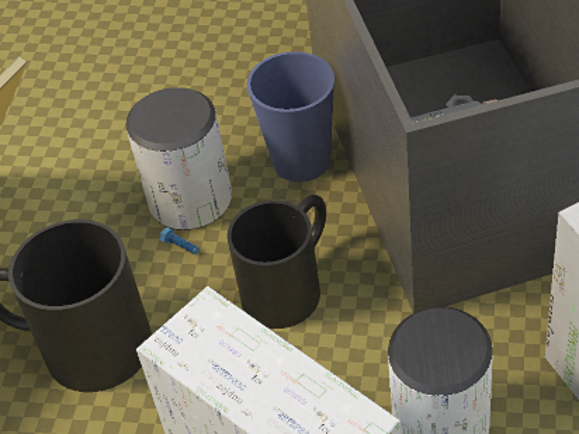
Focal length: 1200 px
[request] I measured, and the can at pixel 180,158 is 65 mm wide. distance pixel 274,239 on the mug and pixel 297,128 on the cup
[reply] 91 mm
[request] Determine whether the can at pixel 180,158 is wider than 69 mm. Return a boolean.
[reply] false
